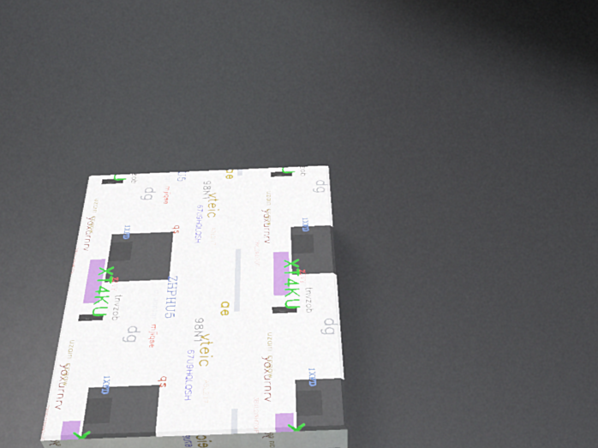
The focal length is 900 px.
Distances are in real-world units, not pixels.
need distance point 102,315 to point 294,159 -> 10.5 centimetres
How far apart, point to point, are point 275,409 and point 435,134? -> 14.2 centimetres
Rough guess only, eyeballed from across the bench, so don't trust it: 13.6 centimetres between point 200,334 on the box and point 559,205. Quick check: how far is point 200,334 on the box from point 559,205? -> 13.4 centimetres
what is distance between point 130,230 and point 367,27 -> 15.7 centimetres
